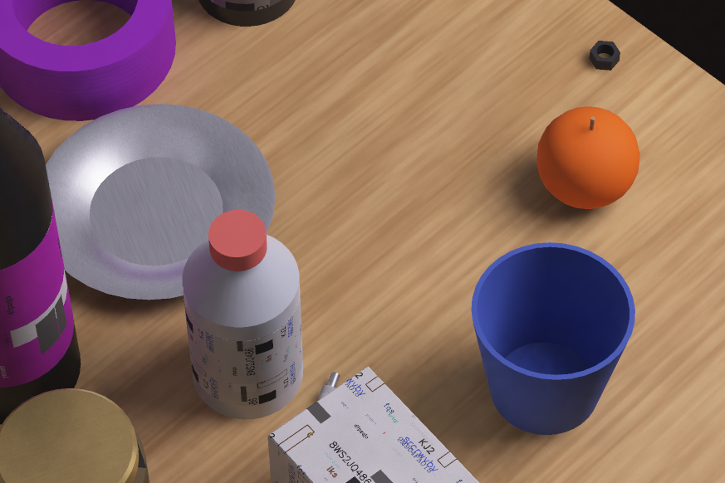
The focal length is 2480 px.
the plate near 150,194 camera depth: 1.46 m
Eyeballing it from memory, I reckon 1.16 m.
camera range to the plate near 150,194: 1.46 m
